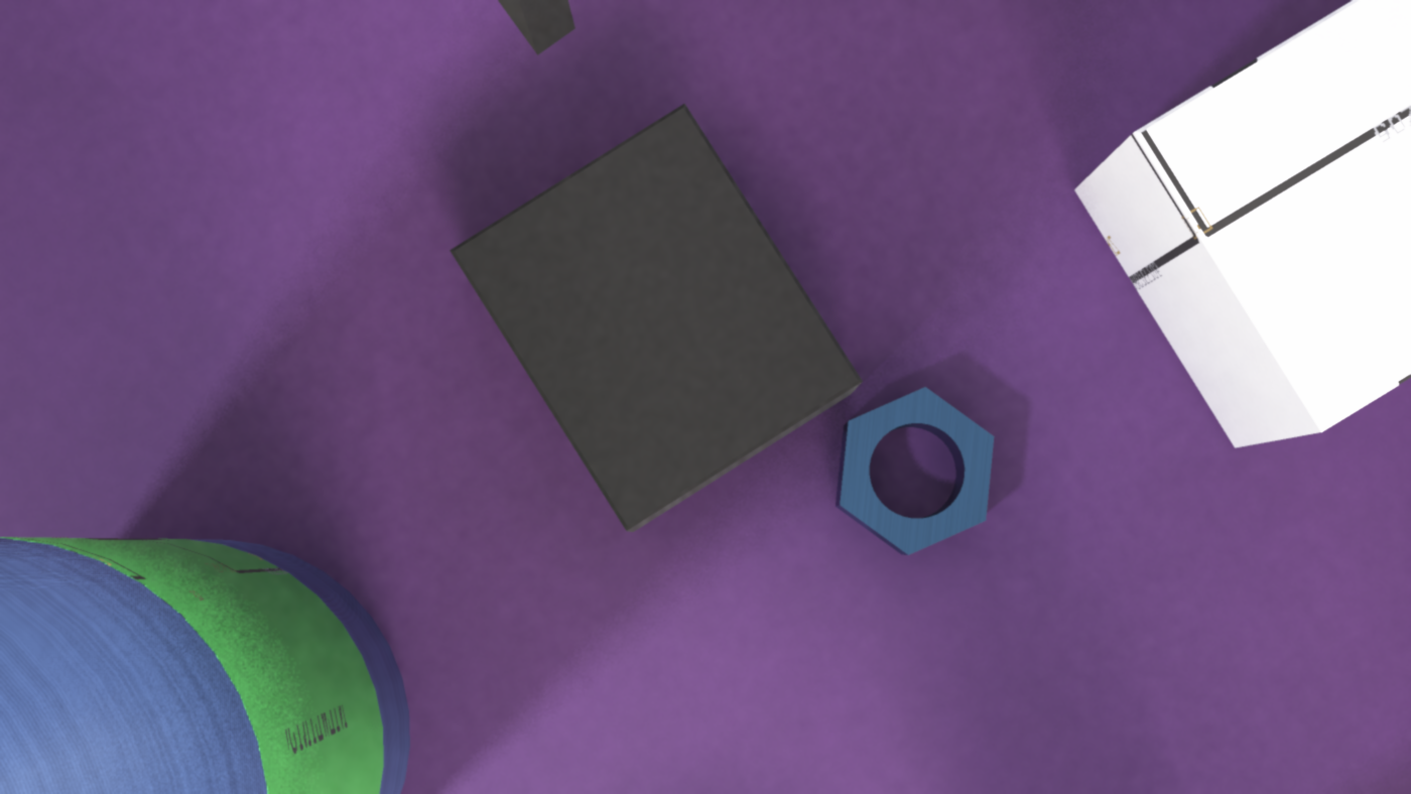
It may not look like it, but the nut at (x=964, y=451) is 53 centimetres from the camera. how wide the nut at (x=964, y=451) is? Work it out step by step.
Distance from the camera ≈ 53.0 cm (your figure)
Edge pixels: (837, 506), (992, 437)
Size in the image = √((992 - 837)² + (506 - 437)²) = 170 px
Focal length ≈ 2140 px
Physical size = distance from the camera × size in the image / focal length = 53.0 × 170 / 2140 = 4.2 cm
